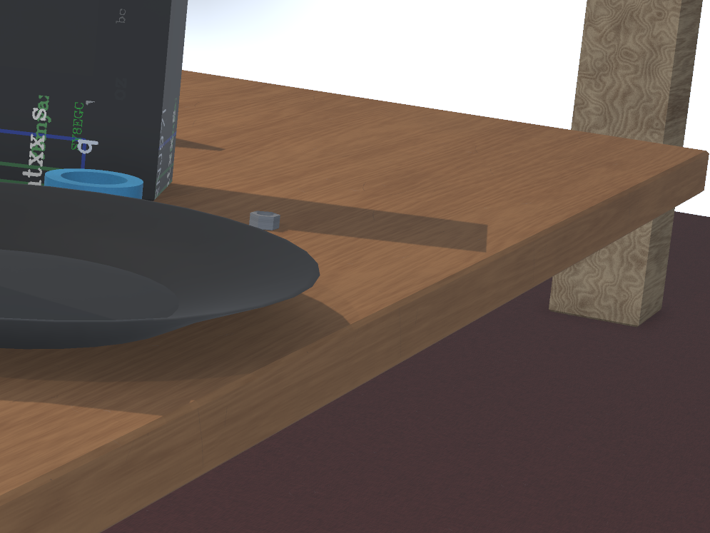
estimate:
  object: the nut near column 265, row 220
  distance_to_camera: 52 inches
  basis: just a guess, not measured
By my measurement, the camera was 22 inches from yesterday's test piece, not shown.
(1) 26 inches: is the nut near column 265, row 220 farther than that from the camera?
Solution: yes
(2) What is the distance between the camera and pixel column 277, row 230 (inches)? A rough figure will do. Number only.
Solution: 42
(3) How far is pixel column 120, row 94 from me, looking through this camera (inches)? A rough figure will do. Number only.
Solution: 43
